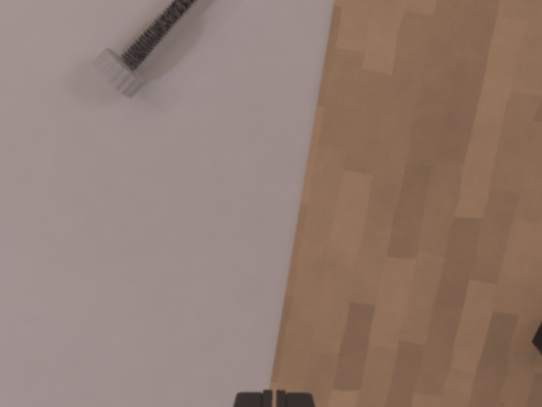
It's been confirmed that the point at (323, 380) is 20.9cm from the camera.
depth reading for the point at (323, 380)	20.9cm.
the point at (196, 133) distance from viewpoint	19.5cm.
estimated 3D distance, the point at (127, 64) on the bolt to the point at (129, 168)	3.6cm.
